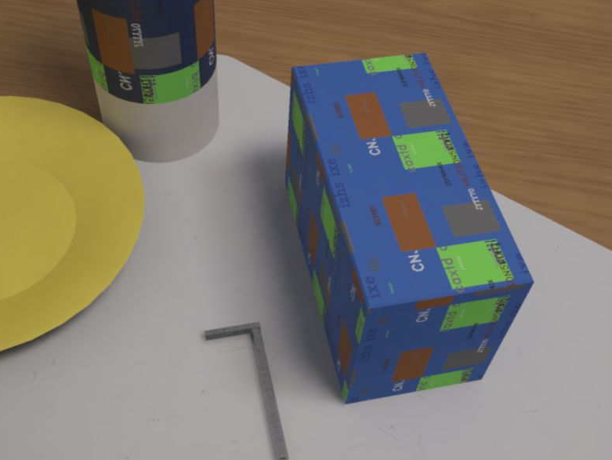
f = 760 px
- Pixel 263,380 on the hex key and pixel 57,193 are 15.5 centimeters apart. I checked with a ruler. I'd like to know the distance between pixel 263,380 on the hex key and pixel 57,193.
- 15.5 centimeters
